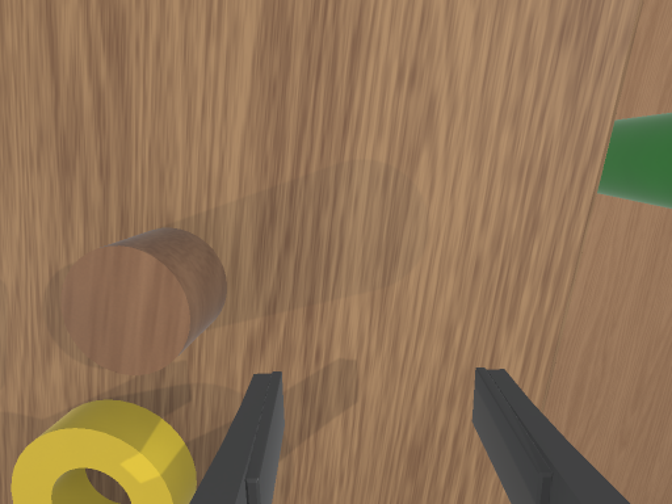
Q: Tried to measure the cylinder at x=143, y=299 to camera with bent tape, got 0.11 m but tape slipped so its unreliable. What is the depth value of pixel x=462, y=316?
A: 0.157 m
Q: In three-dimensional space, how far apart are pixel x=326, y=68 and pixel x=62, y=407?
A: 0.165 m
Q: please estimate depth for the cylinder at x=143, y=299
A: 0.134 m
